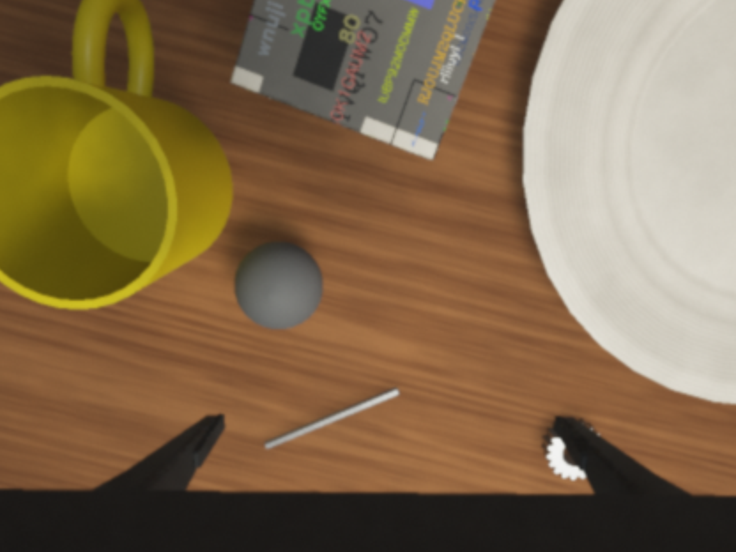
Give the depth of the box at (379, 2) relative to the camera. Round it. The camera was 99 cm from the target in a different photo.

about 22 cm

